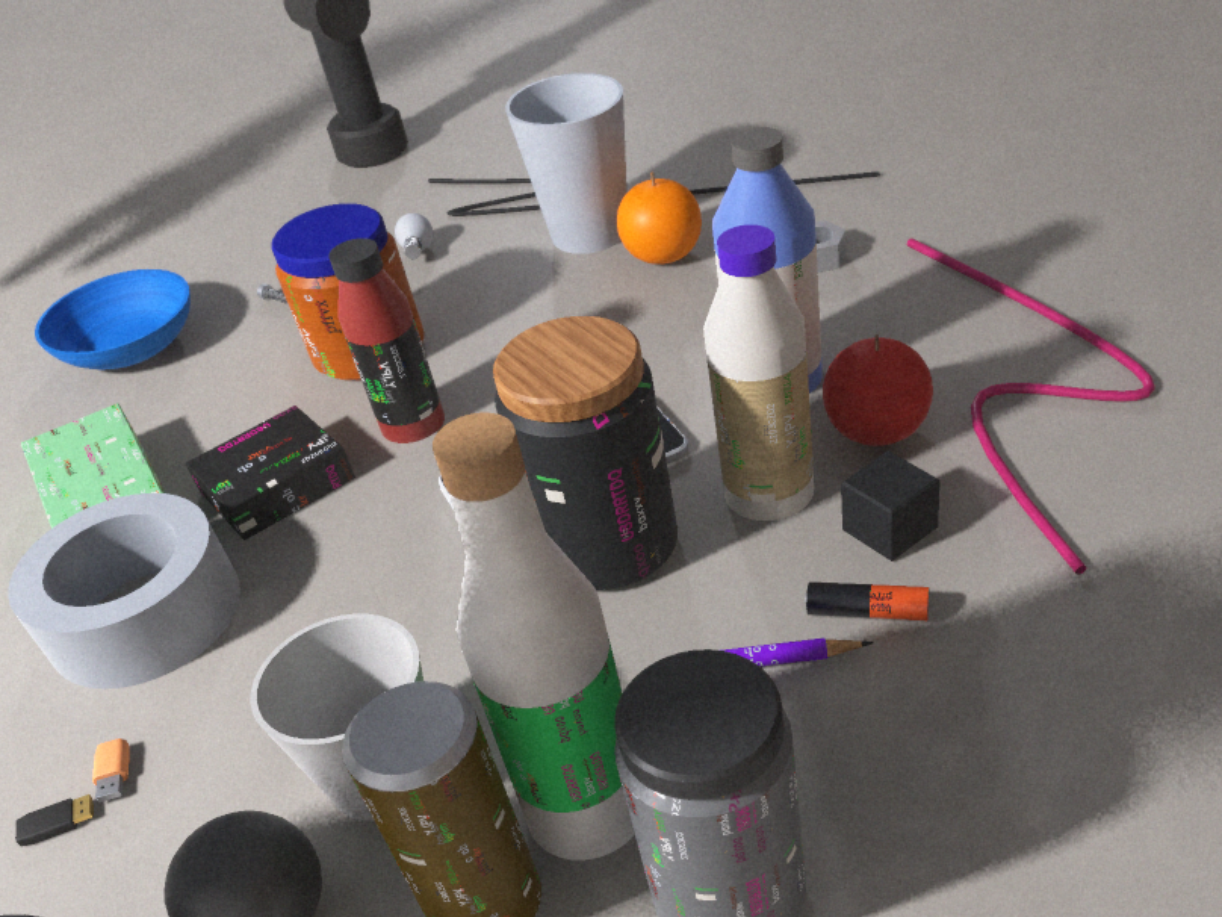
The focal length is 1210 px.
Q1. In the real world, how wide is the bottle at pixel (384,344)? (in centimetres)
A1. about 4.3 cm

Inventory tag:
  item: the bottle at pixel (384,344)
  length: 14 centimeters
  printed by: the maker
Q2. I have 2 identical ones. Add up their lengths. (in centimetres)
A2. 28 cm

